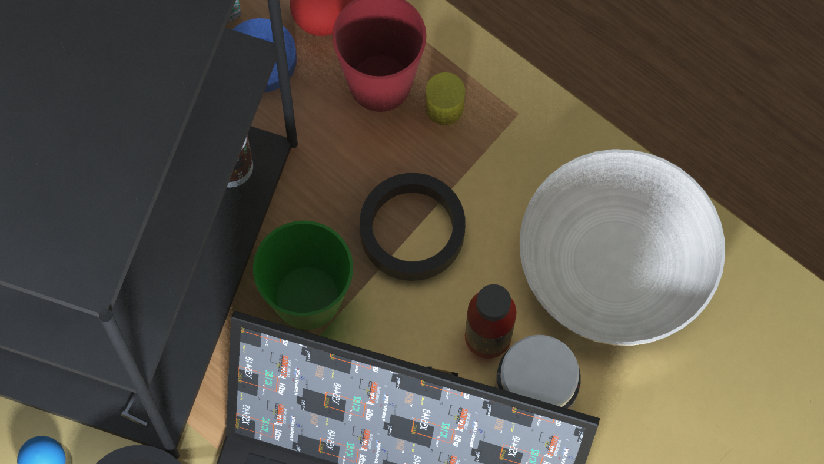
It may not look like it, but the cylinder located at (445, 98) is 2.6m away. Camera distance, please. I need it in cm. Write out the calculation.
Depth = 260.0 cm (from the question)
So the depth is 260.0 cm.
